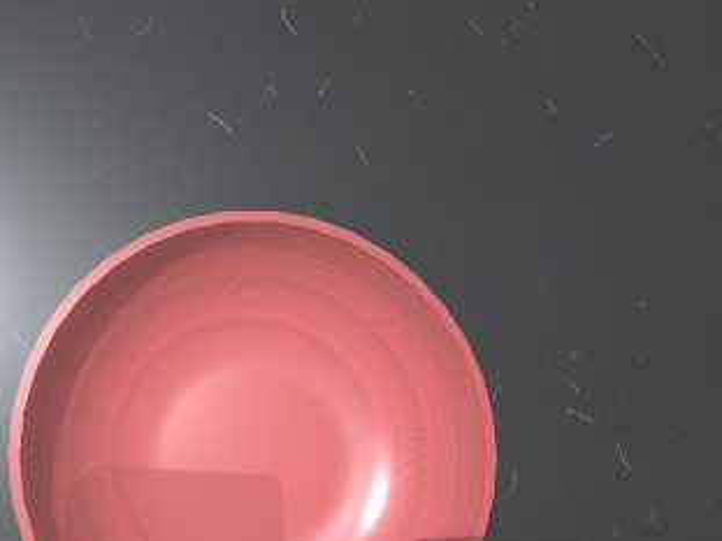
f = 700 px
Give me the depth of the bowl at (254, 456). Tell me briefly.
Along the camera's viewing axis, the bowl at (254, 456) is 20.2 centimeters out.
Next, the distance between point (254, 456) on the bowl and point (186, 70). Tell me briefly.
Between point (254, 456) on the bowl and point (186, 70), the distance is 13 centimeters.
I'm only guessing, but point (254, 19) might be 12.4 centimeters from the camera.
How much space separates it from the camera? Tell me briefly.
The camera is separated from point (254, 19) by 24 centimeters.
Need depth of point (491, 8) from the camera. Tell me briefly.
The depth of point (491, 8) is 27.4 centimeters.
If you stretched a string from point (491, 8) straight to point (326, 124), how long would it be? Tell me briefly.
As the crow flies, point (491, 8) to point (326, 124) is 9.5 centimeters.
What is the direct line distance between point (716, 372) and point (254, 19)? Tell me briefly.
Going straight from point (716, 372) to point (254, 19) covers 23.4 centimeters.
